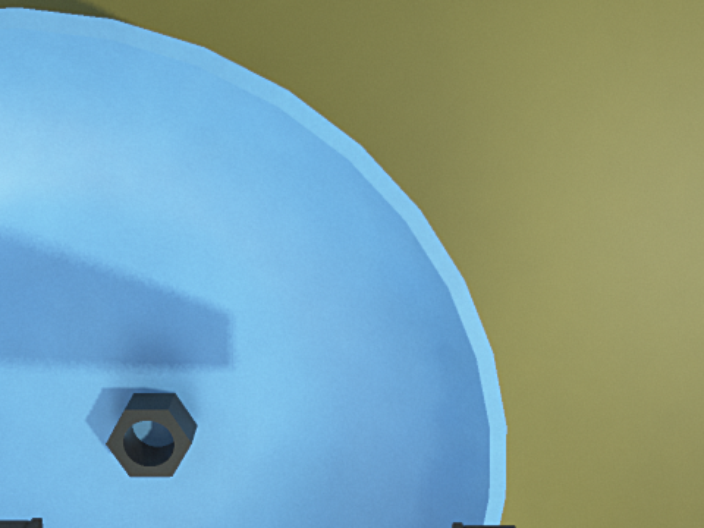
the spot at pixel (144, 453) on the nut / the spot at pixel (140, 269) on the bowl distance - 4.2cm.
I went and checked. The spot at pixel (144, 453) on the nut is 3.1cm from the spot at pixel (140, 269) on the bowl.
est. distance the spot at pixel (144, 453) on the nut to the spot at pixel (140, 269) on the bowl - 3.1cm.
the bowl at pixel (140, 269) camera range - 11.1cm.
